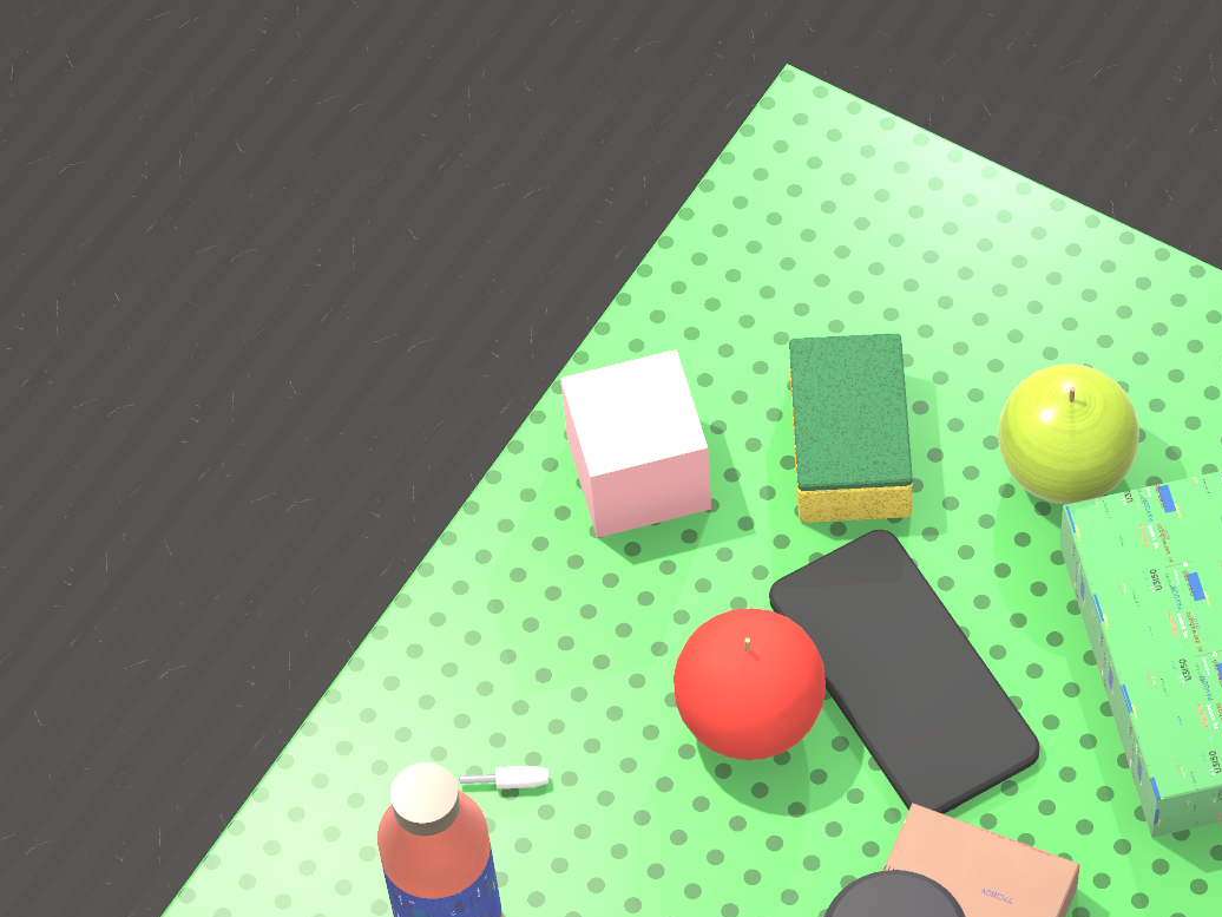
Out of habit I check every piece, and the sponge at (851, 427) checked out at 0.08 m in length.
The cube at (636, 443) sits 1.72 m from the camera.
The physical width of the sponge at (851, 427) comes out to 0.05 m.
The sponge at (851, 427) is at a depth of 1.75 m.
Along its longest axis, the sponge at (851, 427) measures 0.08 m.
